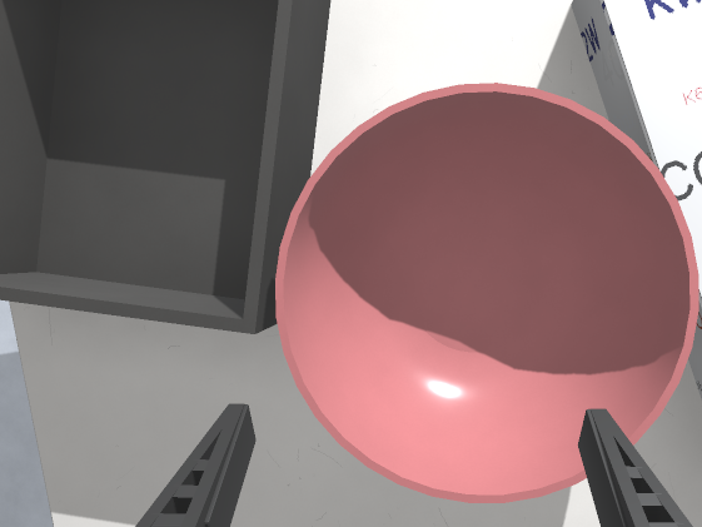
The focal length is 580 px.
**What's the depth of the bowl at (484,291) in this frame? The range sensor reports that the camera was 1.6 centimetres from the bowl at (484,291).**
1.6 centimetres can't be right. It looks like about 25.3 centimetres.

